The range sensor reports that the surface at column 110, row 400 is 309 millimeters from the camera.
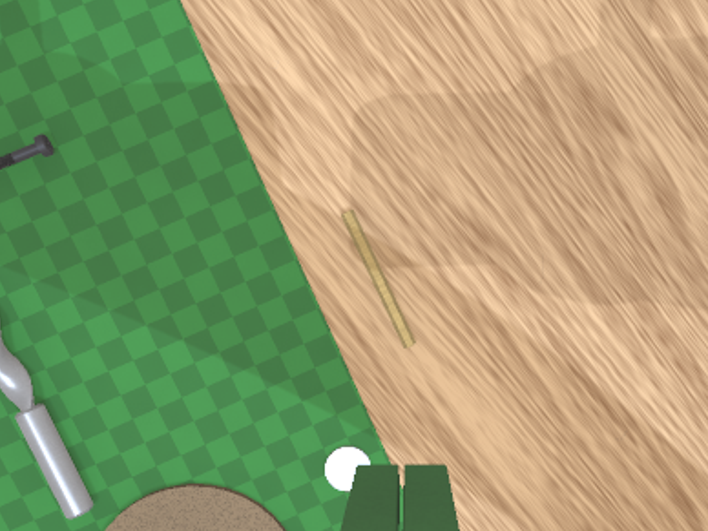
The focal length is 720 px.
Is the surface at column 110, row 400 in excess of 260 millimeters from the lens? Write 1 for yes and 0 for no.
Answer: 1
